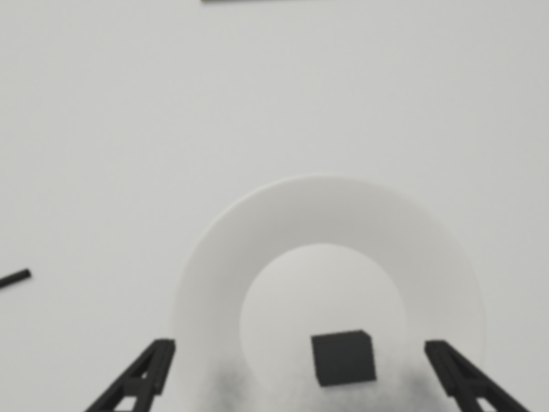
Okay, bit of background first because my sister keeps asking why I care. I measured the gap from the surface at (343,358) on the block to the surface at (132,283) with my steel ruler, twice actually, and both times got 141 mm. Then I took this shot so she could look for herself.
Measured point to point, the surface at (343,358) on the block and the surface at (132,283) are 141 mm apart.
